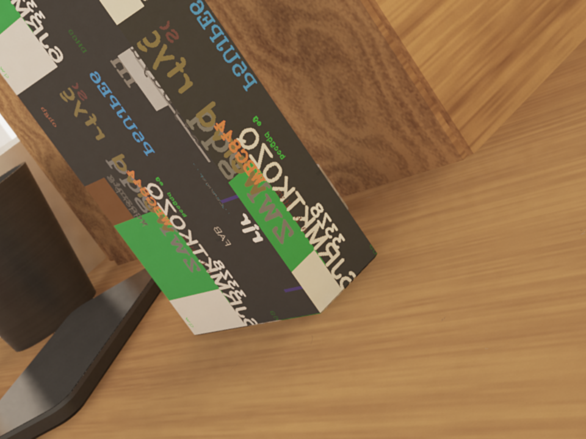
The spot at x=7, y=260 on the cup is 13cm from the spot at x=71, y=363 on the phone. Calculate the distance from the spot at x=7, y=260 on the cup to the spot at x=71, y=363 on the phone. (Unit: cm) 13
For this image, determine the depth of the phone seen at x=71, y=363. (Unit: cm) 50.9
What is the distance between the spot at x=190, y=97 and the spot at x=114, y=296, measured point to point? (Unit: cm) 23
